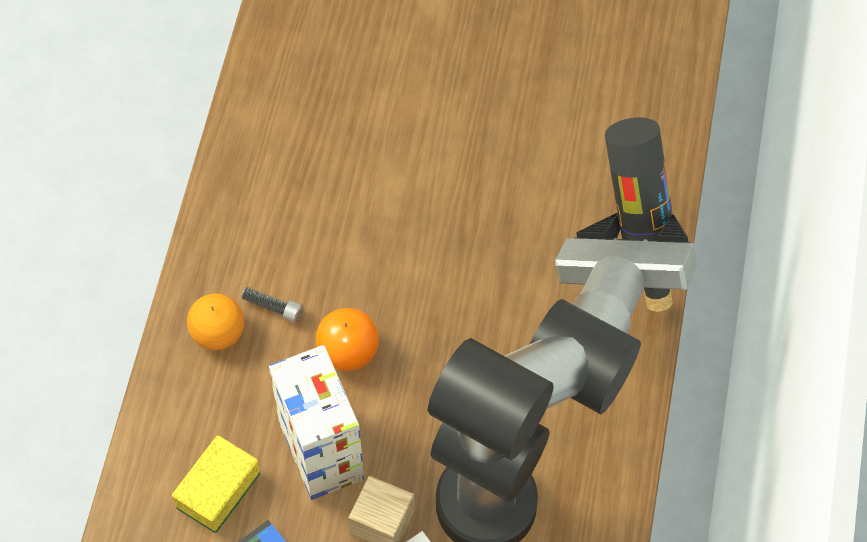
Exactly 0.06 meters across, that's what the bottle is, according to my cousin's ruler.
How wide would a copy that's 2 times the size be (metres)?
0.12 meters.
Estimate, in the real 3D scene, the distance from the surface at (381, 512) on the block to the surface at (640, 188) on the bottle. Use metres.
0.46 meters.
